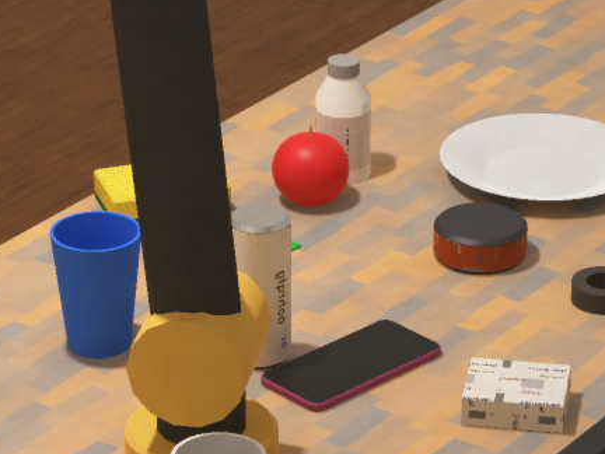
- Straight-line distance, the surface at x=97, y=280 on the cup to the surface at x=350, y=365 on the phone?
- Approx. 0.22 metres
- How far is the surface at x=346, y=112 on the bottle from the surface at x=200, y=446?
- Approx. 0.63 metres
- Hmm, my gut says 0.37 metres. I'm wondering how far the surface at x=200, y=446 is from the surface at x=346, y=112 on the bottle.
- Approx. 0.63 metres
